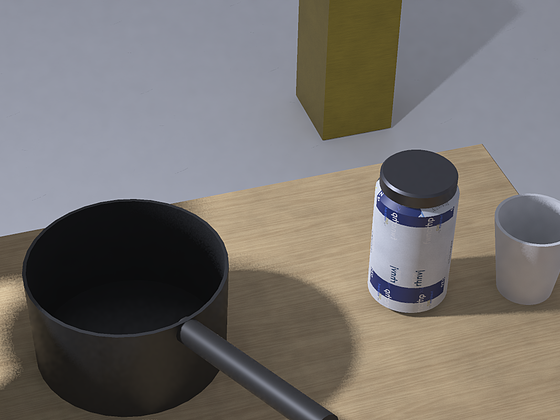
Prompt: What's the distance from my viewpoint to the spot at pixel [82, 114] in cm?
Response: 269.7

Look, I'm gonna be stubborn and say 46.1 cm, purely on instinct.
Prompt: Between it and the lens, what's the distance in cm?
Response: 269.7

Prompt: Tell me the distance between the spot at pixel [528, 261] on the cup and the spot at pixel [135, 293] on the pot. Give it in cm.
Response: 35

